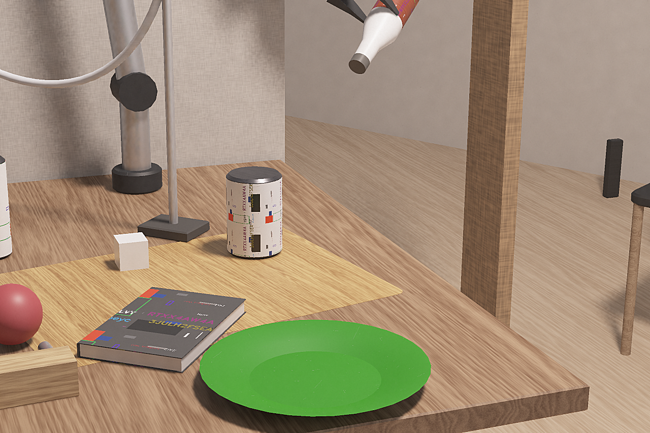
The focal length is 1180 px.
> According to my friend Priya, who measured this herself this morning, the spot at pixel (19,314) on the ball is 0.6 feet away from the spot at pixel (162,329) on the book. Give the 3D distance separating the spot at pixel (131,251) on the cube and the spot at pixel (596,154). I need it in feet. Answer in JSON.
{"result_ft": 14.9}
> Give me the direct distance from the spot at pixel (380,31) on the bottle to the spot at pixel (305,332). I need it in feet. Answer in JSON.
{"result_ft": 3}
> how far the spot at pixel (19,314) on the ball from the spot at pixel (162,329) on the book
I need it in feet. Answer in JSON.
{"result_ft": 0.6}
